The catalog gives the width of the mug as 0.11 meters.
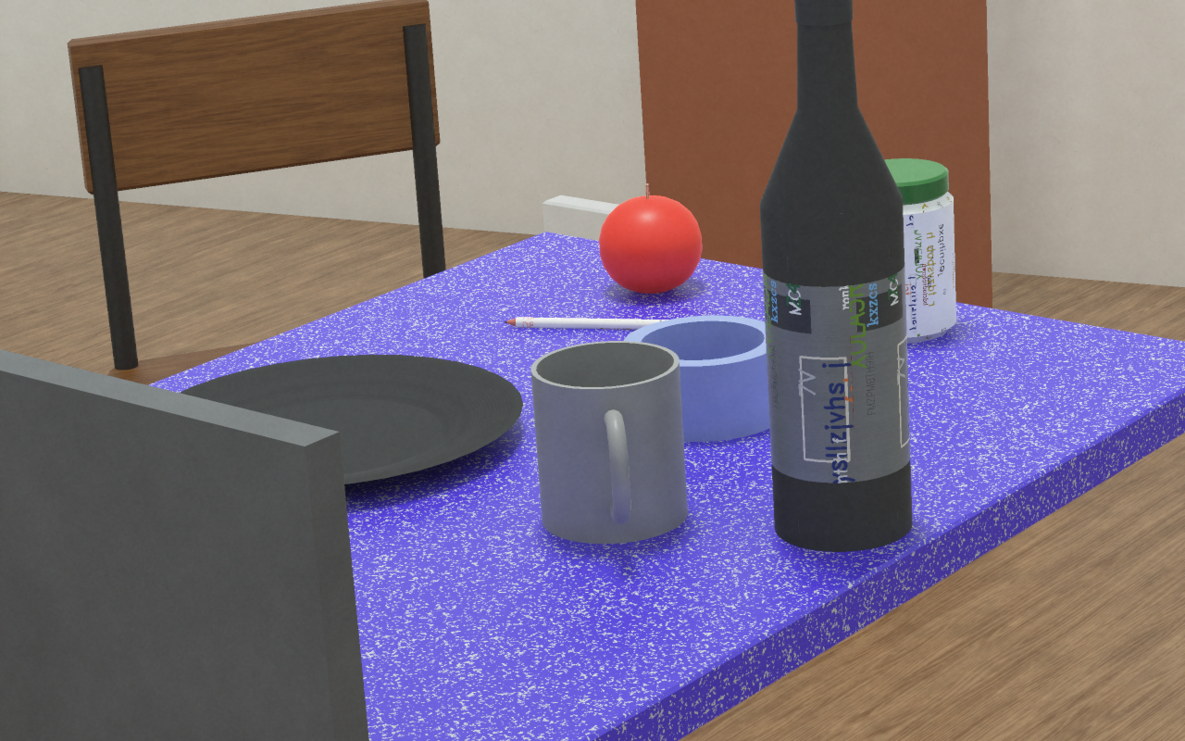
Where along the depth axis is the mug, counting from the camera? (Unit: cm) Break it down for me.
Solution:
True size ≈ 11.0 cm (from the question)
Edges: (536, 446), (683, 438)
Size in pixels = √((683 − 536)² + (446 − 438)²) = 147 px
Focal length ≈ 2900 px
Depth = focal length × true size ÷ size in pixels = 2900 × 11.0 ÷ 147 = 217.0 cm
